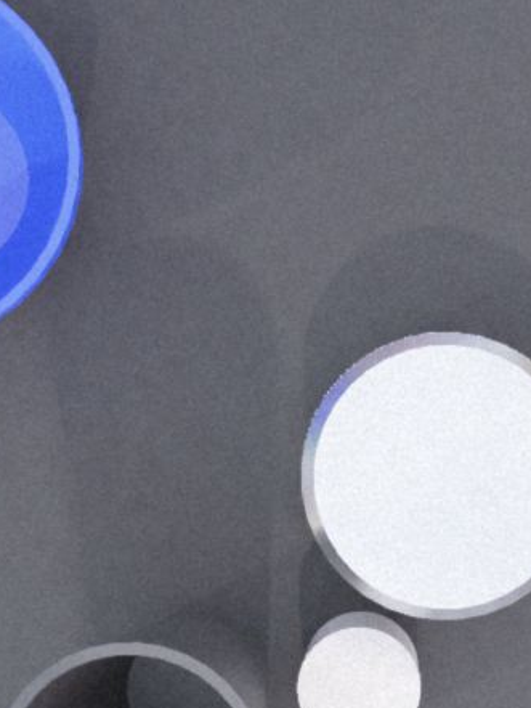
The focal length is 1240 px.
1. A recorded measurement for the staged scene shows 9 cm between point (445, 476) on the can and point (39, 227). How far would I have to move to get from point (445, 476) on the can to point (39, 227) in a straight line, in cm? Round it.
9 cm
